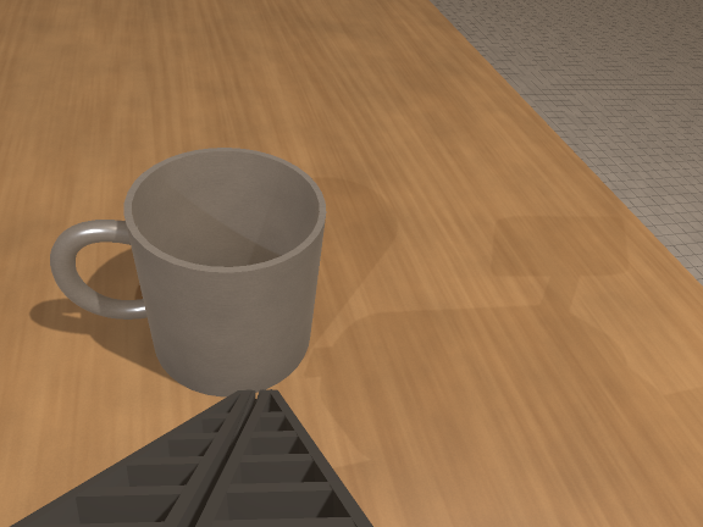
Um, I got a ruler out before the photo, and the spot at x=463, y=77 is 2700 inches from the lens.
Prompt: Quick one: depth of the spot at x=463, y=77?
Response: That 2700 inches doesn't fit this picture. I'd estimate 22.2 inches.

